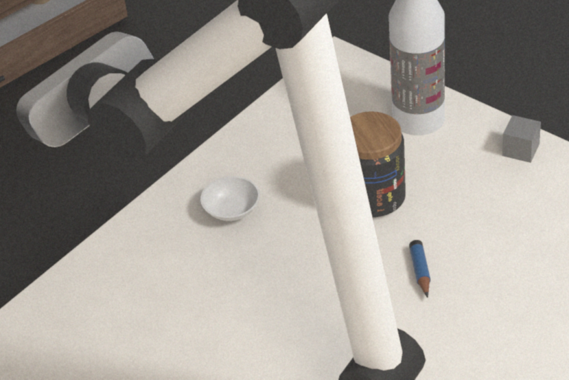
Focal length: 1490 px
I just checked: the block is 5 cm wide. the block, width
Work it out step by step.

Physical size ≈ 5.0 cm (given)
Answer: 5.0 cm
